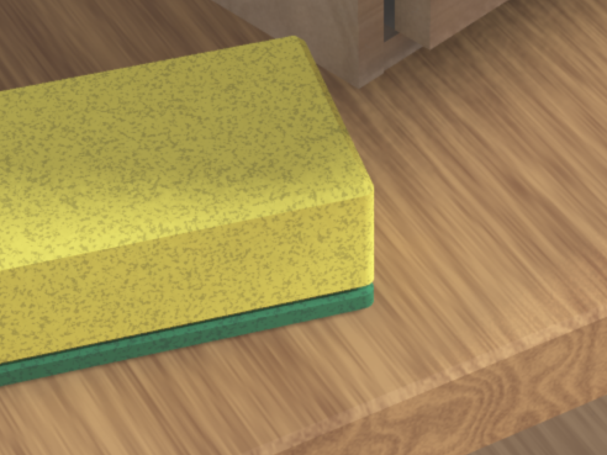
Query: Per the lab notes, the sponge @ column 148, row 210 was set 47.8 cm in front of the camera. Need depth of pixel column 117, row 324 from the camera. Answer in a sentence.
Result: The camera is 48.7 cm from pixel column 117, row 324.
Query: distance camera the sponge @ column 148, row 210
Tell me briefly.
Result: Using the given value, 47.8 cm.
